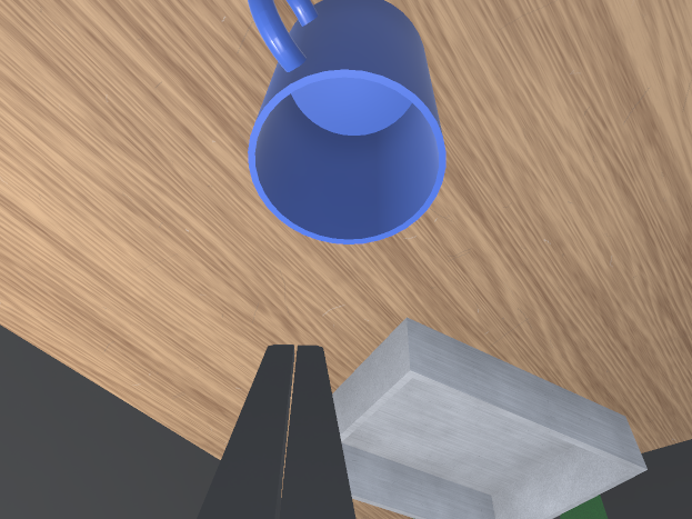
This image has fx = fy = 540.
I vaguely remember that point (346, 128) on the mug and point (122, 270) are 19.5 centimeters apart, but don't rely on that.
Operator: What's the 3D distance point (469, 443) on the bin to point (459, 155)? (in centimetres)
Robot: ~33.4 cm
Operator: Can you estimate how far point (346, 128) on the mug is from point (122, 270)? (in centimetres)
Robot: ~21.4 cm
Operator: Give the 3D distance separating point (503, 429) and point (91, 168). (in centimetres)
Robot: ~43.4 cm
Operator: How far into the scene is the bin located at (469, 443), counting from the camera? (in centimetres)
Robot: ~54.9 cm
